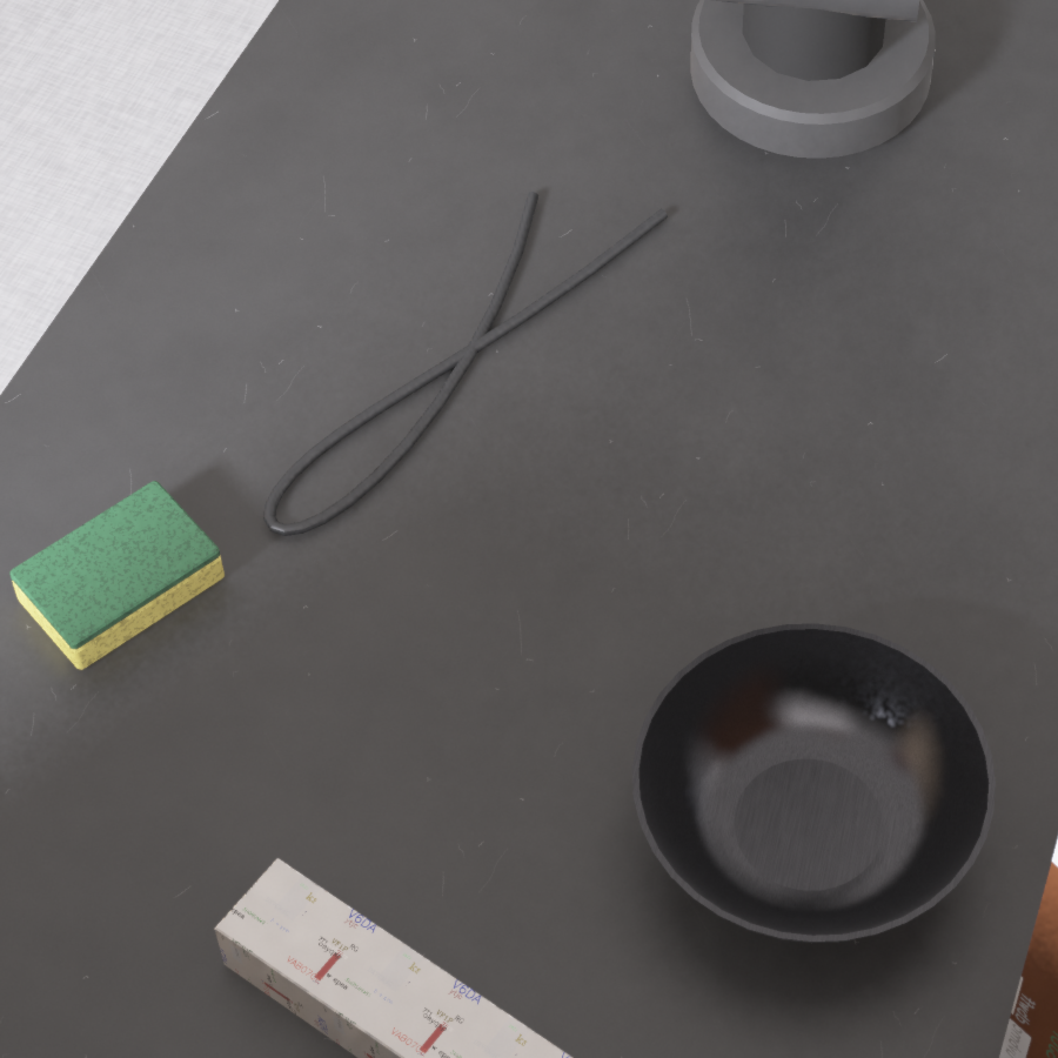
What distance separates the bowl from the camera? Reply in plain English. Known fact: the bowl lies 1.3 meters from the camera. Depth: 1.3 meters.
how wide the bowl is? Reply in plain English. 0.16 meters
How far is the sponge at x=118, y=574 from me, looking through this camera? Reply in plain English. Depth: 1.33 meters.
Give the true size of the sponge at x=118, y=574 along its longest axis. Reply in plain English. 0.09 meters end to end.
